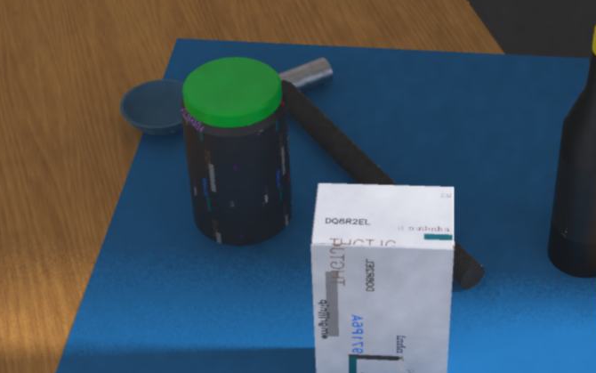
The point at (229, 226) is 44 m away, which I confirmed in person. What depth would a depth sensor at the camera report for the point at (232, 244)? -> Roughly 44.9 inches from the viewpoint.
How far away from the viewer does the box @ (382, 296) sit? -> Somewhere near 36.2 inches.
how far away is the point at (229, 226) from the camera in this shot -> 44 m can't be right. It looks like about 44.4 inches.
